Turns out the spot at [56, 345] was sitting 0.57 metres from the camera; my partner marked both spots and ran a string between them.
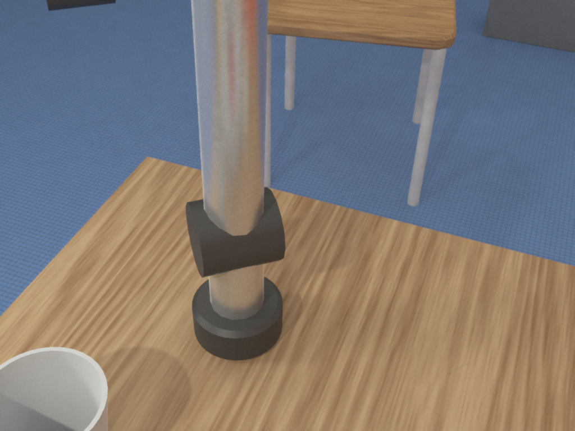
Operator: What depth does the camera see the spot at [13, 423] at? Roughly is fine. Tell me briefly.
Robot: Depth: 0.47 metres.
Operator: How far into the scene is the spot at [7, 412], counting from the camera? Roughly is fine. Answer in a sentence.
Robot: The camera is 0.46 metres from the spot at [7, 412].
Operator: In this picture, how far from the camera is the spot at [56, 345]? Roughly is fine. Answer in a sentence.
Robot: The answer is 0.57 metres.
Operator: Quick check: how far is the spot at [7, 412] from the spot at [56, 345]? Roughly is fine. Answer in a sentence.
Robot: It comes to 0.11 metres.
